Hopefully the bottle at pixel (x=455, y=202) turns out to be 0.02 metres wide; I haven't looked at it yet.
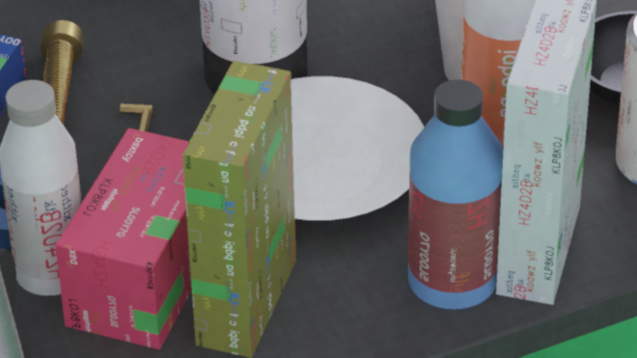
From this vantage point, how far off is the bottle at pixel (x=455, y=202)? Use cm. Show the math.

Actual size ≈ 5.7 cm
Edges: (409, 191), (500, 196)
Apparent size = √((500 − 409)² + (196 − 191)²) = 91 px
Focal length ≈ 2280 px
Distance = focal length × actual size ÷ apparent size = 2280 × 5.7 ÷ 91 = 142.8 cm
